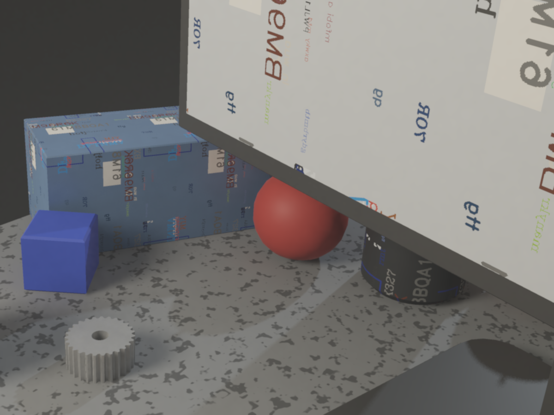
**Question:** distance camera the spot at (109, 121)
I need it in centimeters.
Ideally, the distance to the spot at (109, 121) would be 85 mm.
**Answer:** Approximately 57.5 centimeters.

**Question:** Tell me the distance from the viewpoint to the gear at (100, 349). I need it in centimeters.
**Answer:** That's 43.1 centimeters.

